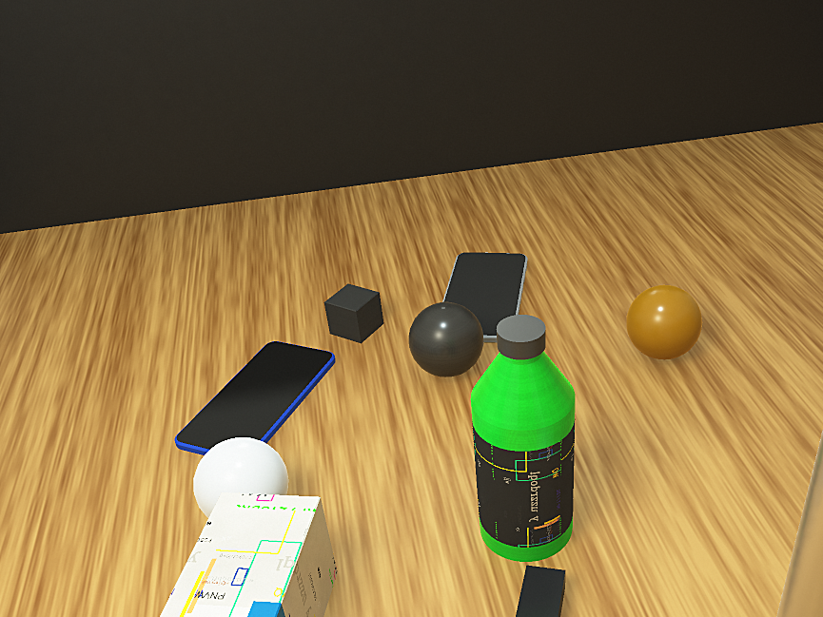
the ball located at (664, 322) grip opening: 6.4 cm
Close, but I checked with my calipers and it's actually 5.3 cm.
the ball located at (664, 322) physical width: 5.3 cm
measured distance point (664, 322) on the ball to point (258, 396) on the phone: 29.5 cm
